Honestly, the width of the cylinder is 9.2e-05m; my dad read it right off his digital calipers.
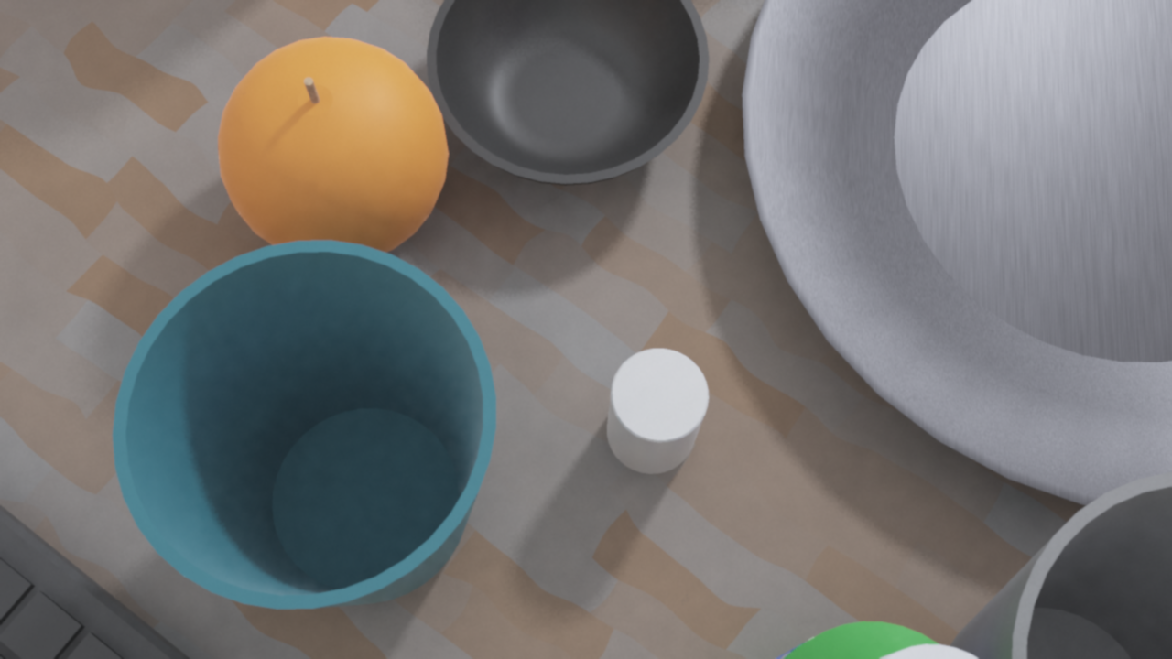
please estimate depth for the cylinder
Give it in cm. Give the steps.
9.2e-05m can't be right, so I'll go by the picture.
True size ≈ 2.6 cm
Opposite edges: (610, 404), (702, 417)
Apparent size = √((702 − 610)² + (417 − 404)²) = 93 px
Focal length ≈ 1280 px
Depth = focal length × true size ÷ apparent size = 1280 × 2.6 ÷ 93 = 35.8 cm
